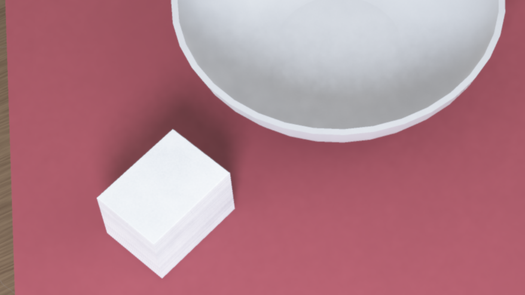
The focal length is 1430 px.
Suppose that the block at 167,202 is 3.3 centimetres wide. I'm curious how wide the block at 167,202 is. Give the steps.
Actual span = 3.3 cm (as stated)
So the width is 3.3 cm.
